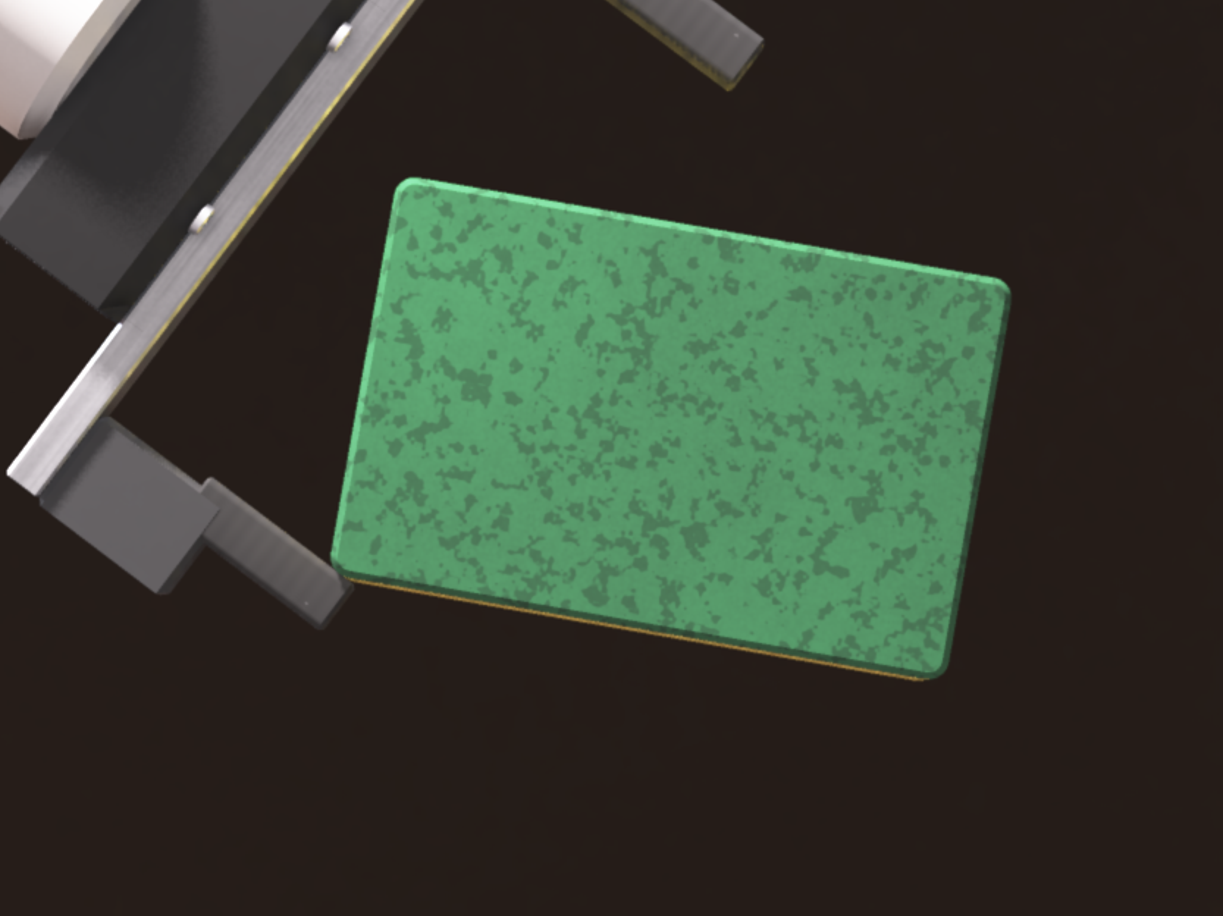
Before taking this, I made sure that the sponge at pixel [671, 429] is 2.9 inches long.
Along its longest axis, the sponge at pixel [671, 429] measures 2.9 inches.
